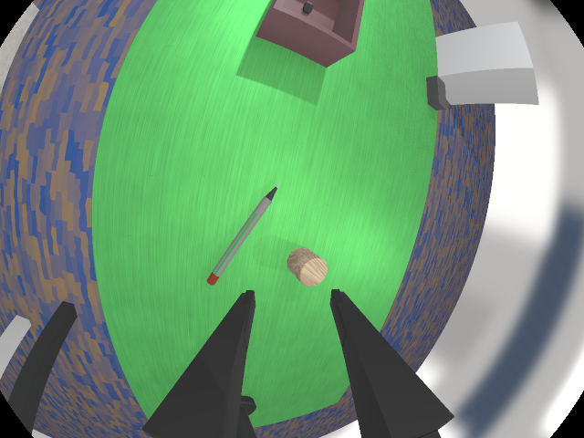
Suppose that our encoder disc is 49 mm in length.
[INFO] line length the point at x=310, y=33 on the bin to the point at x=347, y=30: 64 mm
